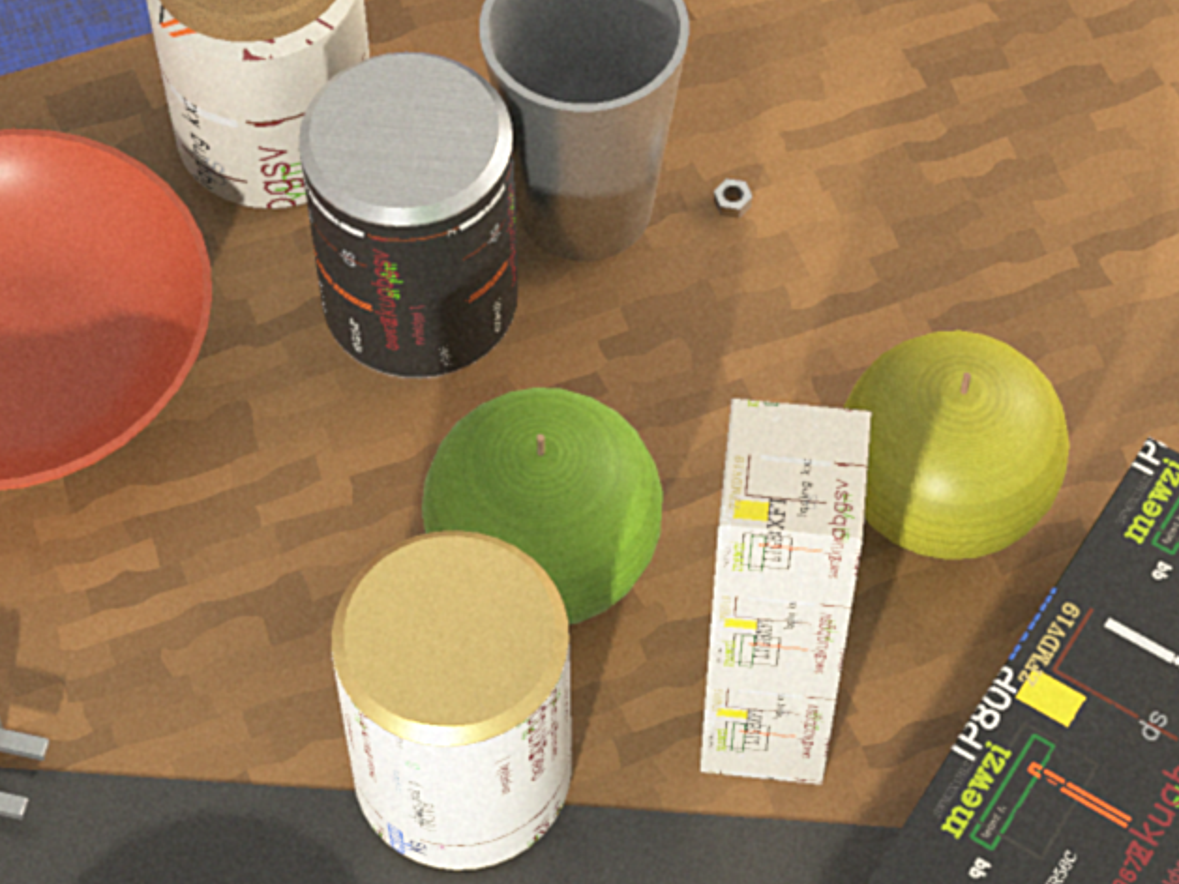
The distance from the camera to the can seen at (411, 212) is 99.2 cm.
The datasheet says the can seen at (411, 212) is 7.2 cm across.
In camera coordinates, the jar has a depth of 102.9 cm.
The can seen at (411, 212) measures 7.2 cm across.
